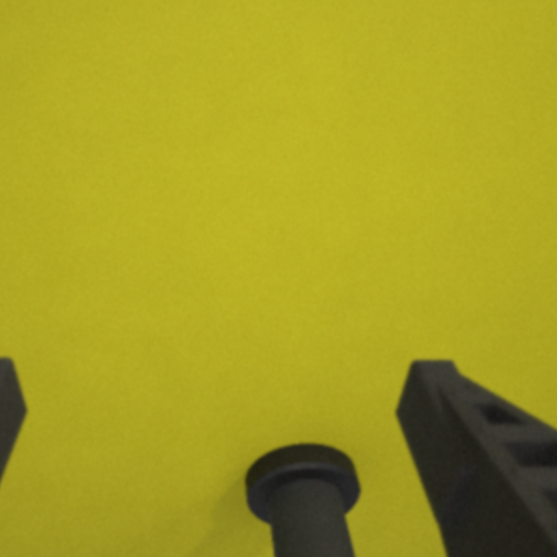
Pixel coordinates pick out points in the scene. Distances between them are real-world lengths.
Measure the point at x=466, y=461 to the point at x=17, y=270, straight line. 26.6 cm.
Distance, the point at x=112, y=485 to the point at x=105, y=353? 14.5 cm.
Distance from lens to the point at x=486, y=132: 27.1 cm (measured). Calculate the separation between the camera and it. 27.1 cm.
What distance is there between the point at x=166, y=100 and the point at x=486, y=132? 15.8 cm.
